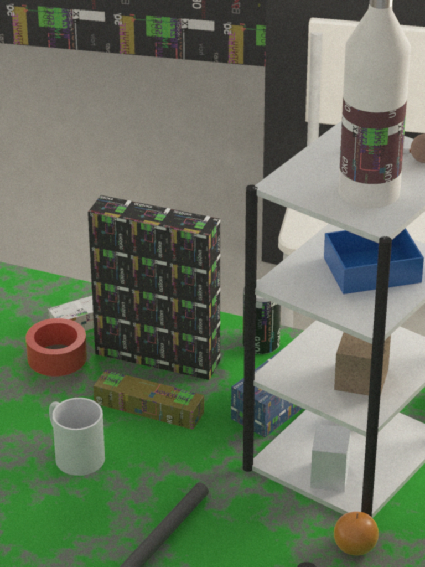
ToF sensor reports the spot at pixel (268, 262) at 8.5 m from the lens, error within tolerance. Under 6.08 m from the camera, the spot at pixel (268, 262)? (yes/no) No
